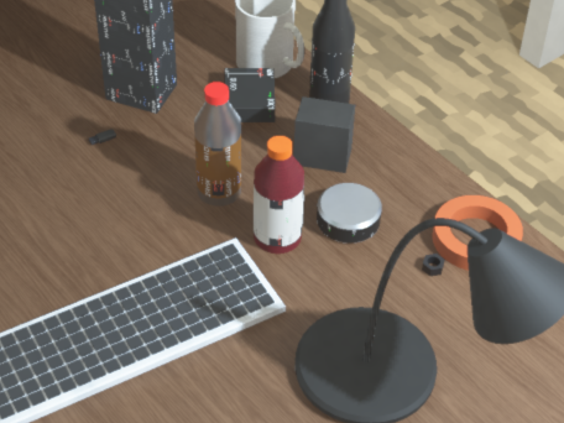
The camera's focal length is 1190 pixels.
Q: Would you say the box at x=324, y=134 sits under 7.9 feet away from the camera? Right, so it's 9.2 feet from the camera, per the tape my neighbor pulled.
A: no
